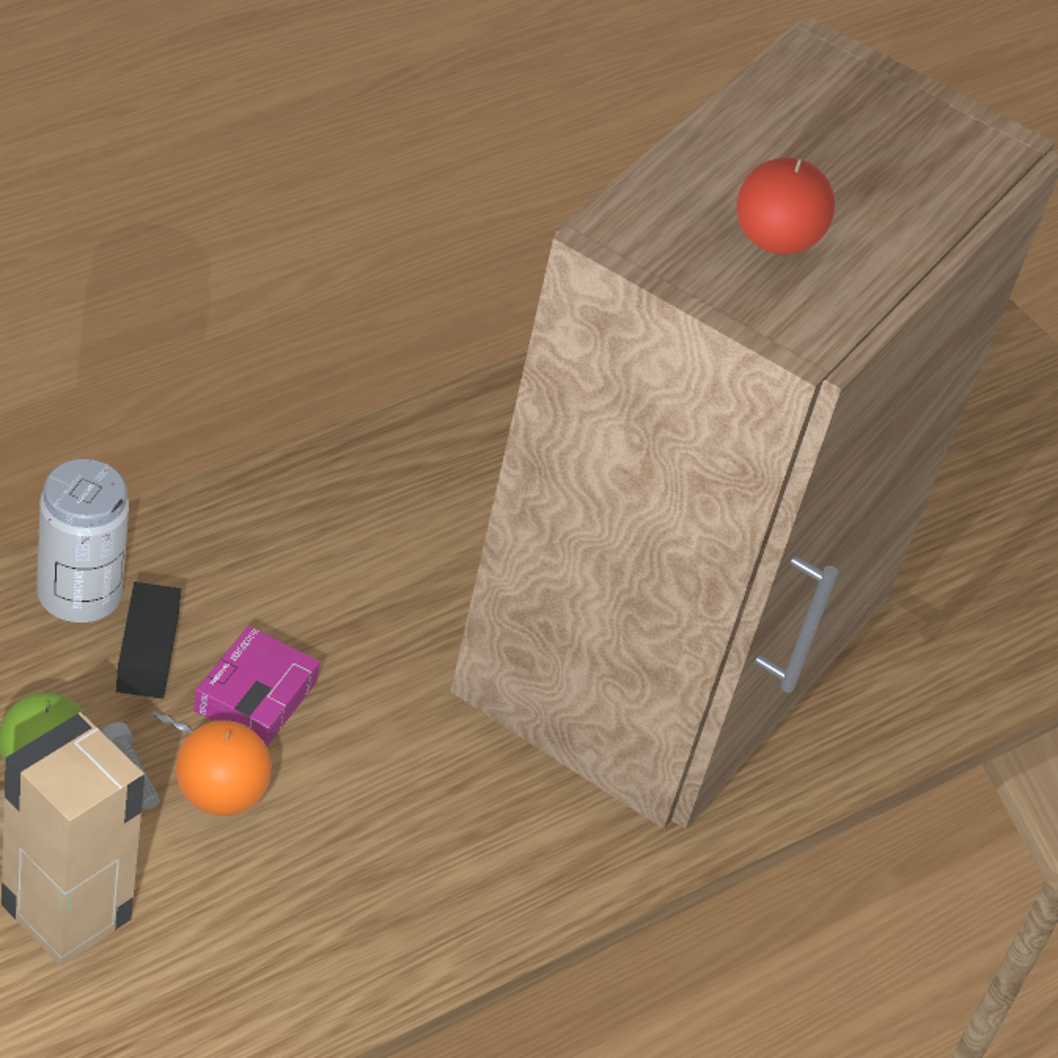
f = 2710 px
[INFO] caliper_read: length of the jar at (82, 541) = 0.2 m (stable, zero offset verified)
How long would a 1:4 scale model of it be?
0.05 m.
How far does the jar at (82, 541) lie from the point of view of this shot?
~3.12 m.
